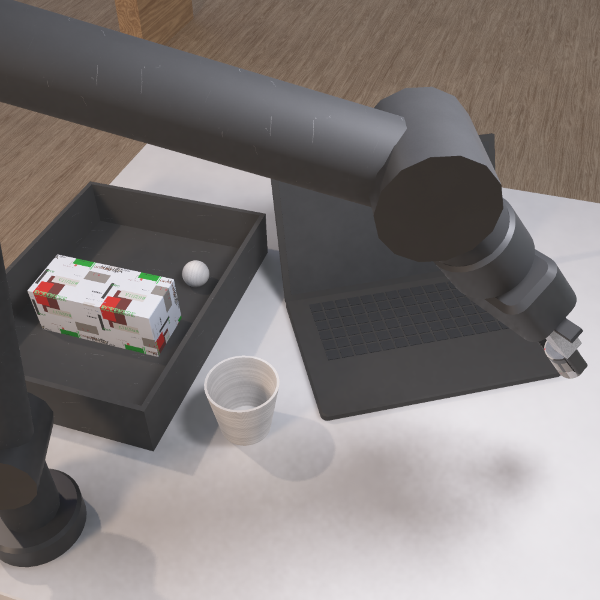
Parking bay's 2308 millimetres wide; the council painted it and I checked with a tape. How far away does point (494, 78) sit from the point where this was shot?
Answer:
3137 millimetres
